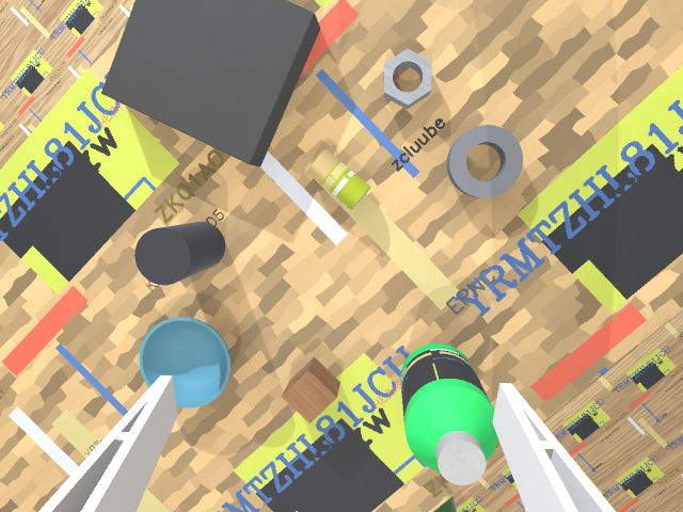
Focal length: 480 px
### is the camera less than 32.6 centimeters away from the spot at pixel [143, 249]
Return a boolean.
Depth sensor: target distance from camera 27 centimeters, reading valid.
True

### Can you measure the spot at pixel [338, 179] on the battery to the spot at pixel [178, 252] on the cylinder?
Approx. 10.4 centimeters

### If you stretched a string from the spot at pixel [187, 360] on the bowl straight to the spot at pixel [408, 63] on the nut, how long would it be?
Approx. 24.8 centimeters

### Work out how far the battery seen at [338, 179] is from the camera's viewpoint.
Approx. 29.6 centimeters

